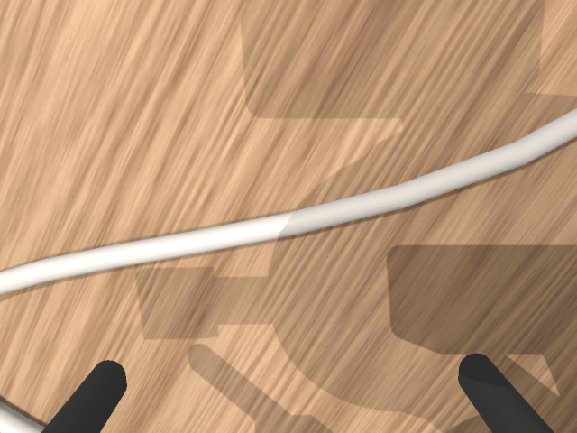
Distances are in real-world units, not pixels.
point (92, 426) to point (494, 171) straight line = 11 cm
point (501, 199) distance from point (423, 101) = 4 cm
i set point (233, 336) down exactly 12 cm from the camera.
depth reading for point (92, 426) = 7 cm
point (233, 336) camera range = 12 cm
